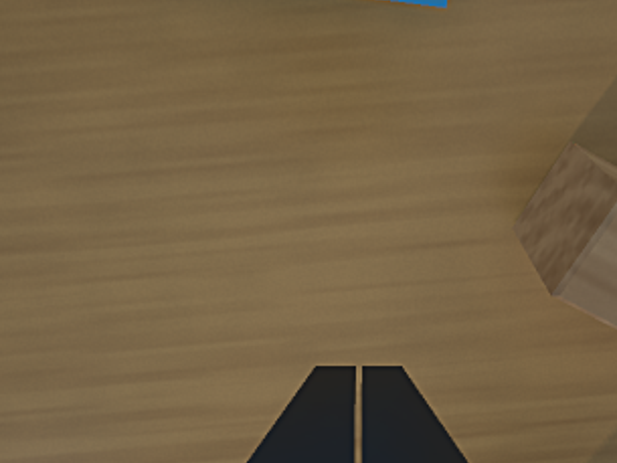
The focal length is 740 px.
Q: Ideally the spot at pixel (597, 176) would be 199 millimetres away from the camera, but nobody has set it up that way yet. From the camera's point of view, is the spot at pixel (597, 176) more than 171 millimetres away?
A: No.
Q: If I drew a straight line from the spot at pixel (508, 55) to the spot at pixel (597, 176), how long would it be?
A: 34 millimetres.
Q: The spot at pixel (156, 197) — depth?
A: 175 millimetres.
